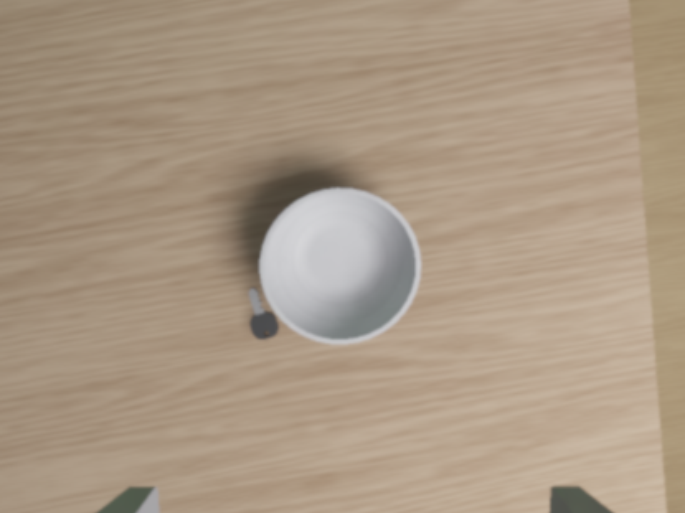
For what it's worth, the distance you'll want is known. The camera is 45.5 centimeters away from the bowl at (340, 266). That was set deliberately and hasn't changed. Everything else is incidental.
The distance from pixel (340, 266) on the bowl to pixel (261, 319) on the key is 6.9 centimeters.
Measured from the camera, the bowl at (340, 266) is 45.5 centimeters away.
